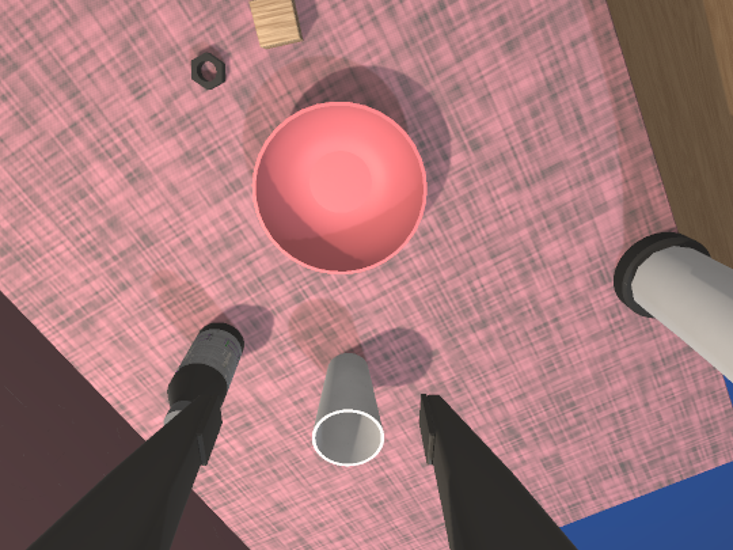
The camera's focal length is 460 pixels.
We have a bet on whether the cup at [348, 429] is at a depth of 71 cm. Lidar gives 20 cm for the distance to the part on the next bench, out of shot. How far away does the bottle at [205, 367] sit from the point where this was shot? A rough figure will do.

42 cm

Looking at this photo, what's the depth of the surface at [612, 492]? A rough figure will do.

62 cm

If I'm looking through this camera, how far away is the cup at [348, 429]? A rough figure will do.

48 cm

